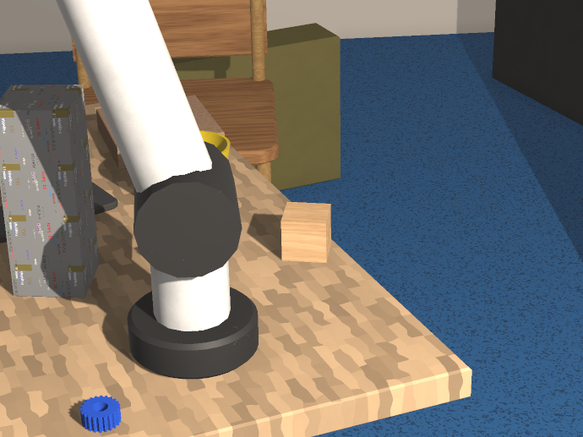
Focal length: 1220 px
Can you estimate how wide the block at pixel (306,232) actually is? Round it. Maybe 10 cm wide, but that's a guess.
5 cm.
